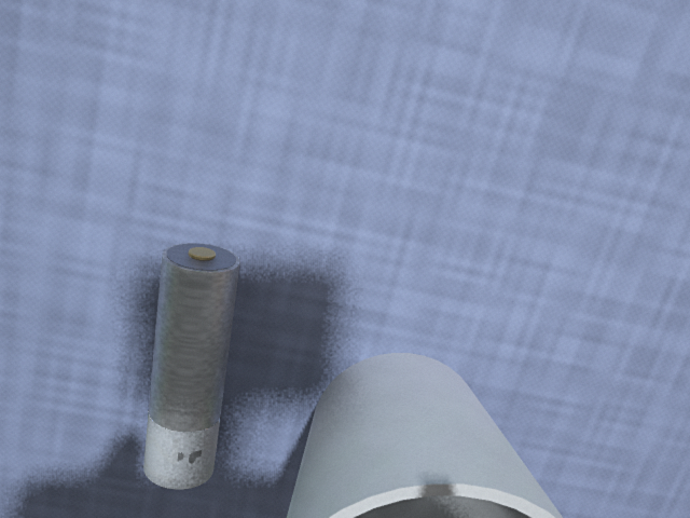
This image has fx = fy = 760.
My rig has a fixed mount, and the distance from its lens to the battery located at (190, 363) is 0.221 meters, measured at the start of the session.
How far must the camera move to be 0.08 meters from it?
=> 0.141 meters
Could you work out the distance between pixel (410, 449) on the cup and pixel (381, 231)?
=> 0.074 meters
